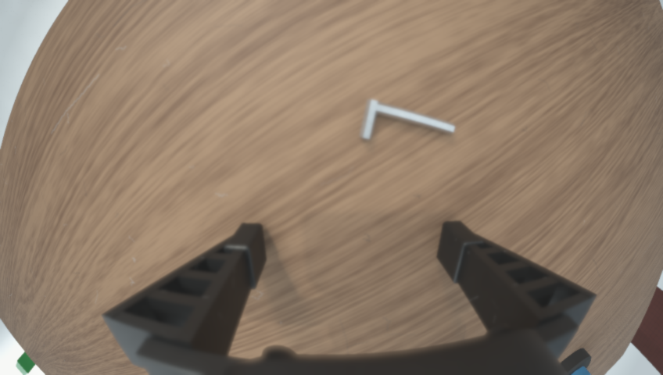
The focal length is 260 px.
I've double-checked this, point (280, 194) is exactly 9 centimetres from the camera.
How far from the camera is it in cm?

9 cm.

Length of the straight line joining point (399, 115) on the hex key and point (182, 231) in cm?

9.5 cm.

